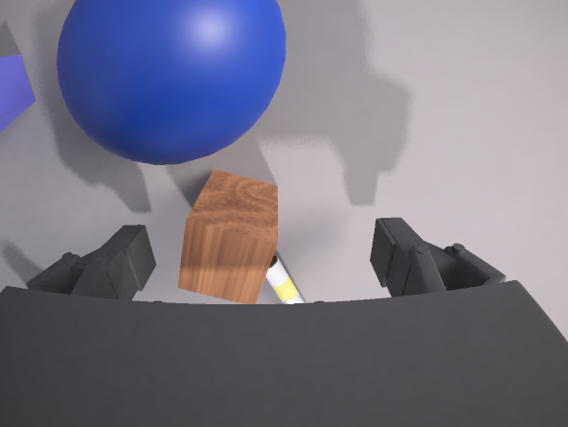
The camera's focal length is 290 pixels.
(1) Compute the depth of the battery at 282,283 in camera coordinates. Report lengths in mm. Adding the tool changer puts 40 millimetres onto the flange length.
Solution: 144 millimetres
